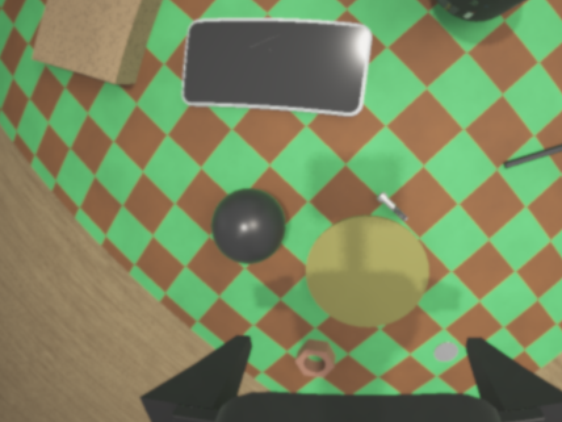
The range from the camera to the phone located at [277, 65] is 26 cm.
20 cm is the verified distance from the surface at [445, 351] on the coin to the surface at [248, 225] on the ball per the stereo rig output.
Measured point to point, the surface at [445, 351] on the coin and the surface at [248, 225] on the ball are 20 cm apart.
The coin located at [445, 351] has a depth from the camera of 28 cm.
